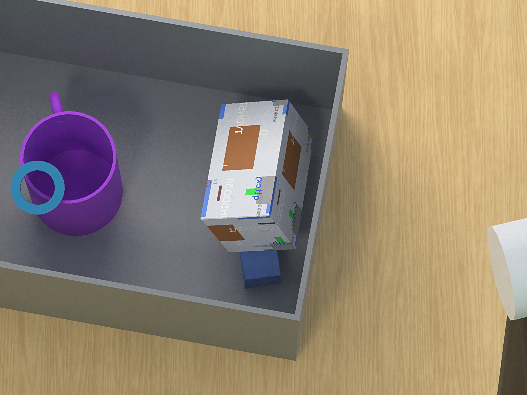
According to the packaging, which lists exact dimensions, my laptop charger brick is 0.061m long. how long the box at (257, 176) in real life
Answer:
around 0.14m
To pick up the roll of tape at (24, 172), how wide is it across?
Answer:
around 0.05m
